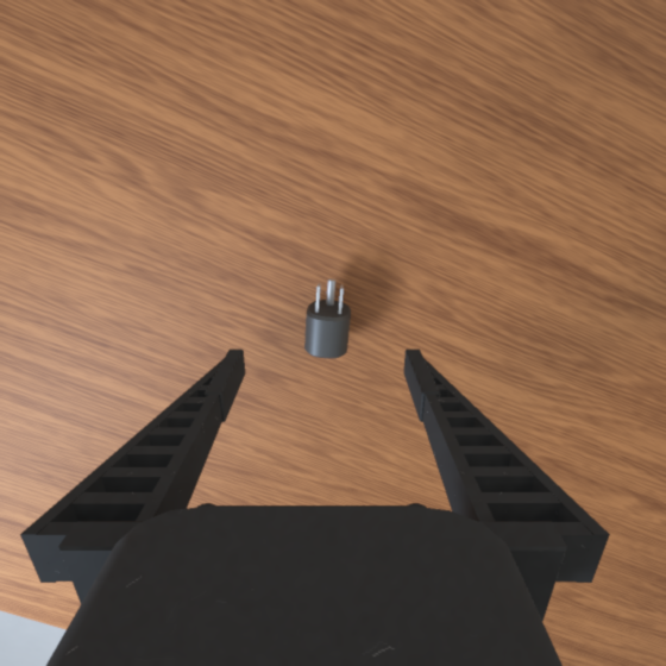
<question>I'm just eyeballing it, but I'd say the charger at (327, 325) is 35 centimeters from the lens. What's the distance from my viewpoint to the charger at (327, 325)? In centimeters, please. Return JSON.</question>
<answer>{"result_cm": 21.6}</answer>
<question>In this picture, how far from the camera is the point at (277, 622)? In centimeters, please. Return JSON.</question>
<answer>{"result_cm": 4.5}</answer>
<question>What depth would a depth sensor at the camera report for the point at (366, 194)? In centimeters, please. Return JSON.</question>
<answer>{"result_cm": 21.4}</answer>
